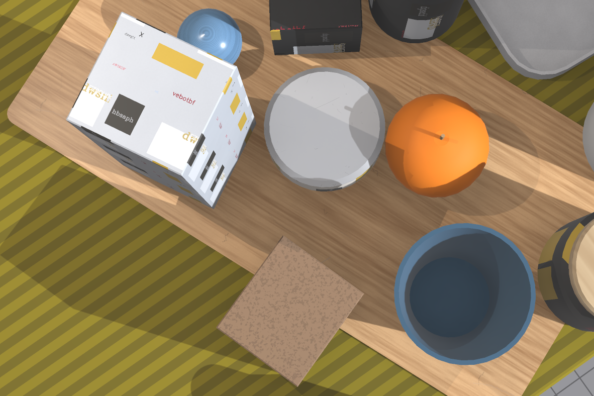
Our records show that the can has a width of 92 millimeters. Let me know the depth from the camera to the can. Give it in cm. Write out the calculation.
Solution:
True size ≈ 9.2 cm (as stated)
Edges: (267, 110), (381, 148)
Size in the image = √((381 − 267)² + (148 − 110)²) = 120 px
Focal length ≈ 1180 px
Depth = focal length × true size / size in the image = 1180 × 9.2 / 120 = 90.5 cm
